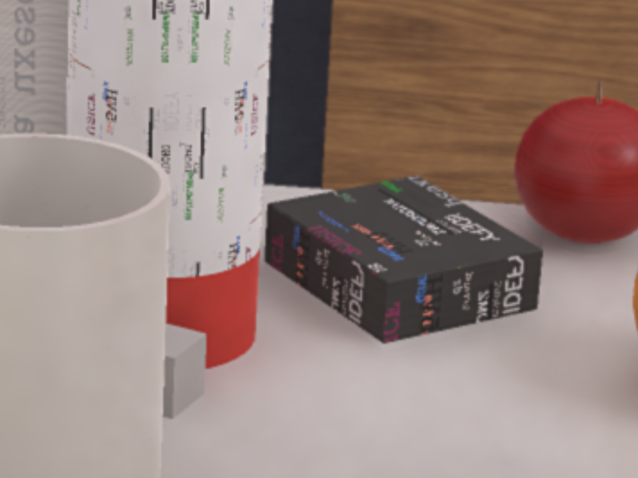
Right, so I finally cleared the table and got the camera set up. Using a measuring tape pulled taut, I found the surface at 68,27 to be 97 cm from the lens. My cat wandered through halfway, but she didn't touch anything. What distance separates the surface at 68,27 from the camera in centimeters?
It's 97 cm away.
